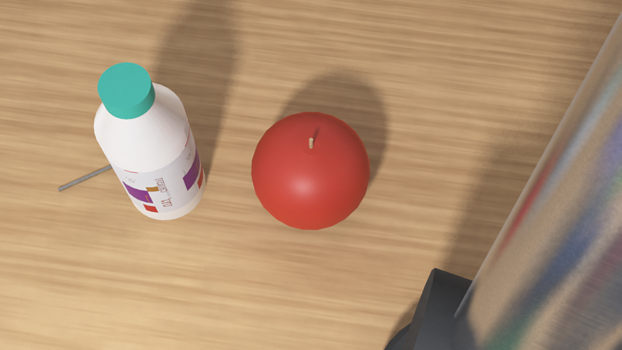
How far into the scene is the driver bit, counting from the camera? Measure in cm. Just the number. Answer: 54.5
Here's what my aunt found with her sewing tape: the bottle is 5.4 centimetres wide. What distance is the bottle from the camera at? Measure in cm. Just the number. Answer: 43.7
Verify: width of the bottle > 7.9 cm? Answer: No
